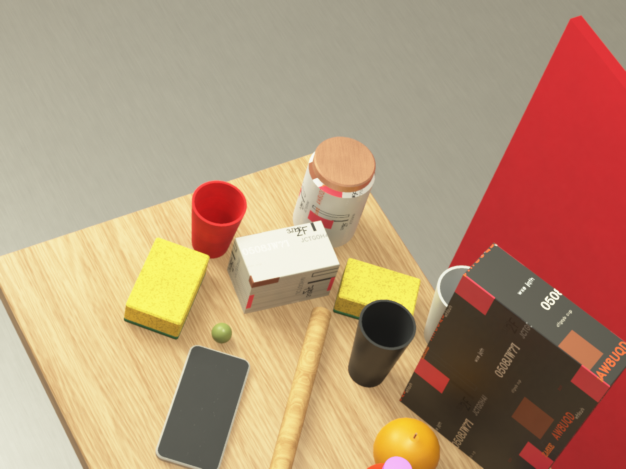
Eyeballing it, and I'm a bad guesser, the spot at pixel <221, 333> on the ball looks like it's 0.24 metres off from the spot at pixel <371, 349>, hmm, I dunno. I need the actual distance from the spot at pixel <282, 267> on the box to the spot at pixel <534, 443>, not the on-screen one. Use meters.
Roughly 0.36 metres.
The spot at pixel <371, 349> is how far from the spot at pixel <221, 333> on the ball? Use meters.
Roughly 0.19 metres.
